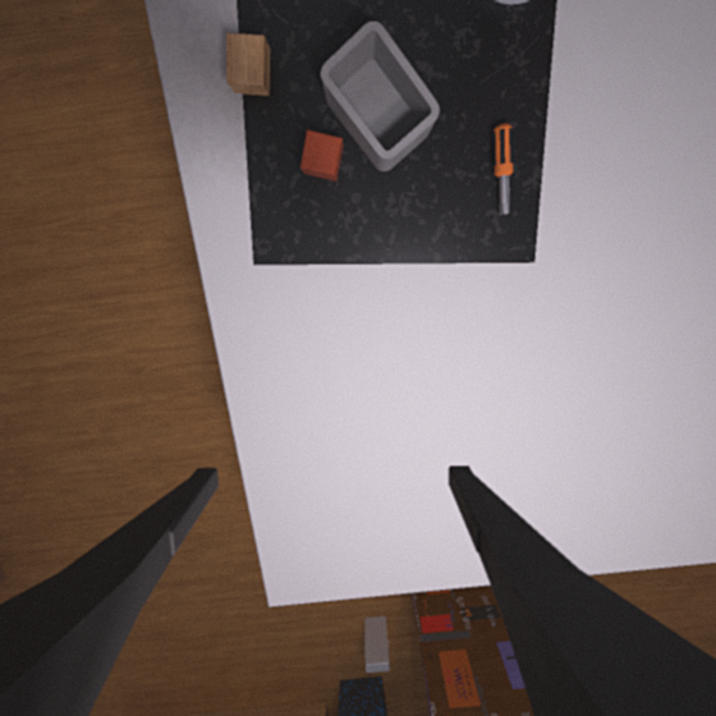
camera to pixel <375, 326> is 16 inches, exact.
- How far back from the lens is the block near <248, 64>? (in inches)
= 13.2
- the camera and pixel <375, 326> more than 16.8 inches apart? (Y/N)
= N
